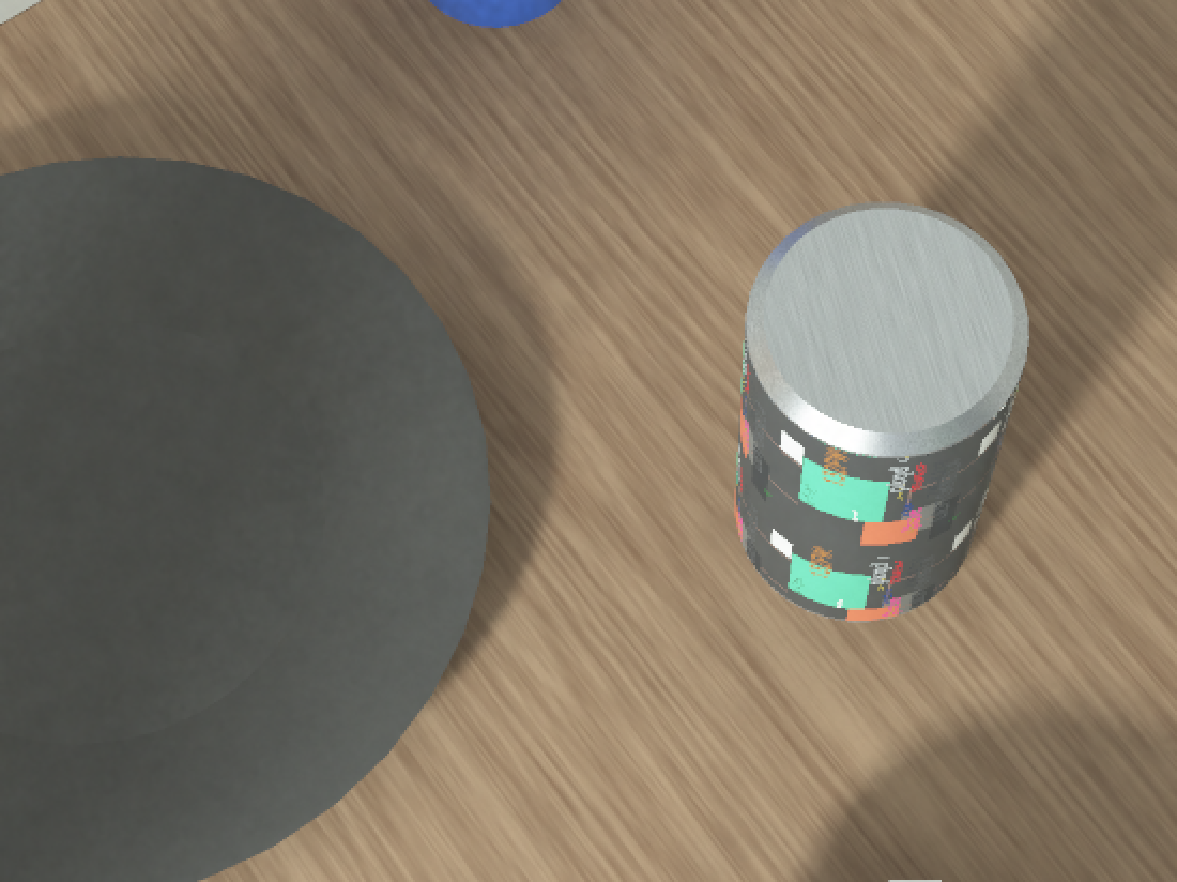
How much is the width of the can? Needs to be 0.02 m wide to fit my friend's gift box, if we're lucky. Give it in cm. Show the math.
Depth ≈ 59.9 cm
Edges: (740, 403), (1009, 419)
Size in pixels = √((1009 − 740)² + (419 − 403)²) = 269 px
Focal length ≈ 2540 px
Actual size = depth × size in pixels / focal length = 59.9 × 269 / 2540 = 6.3 cm
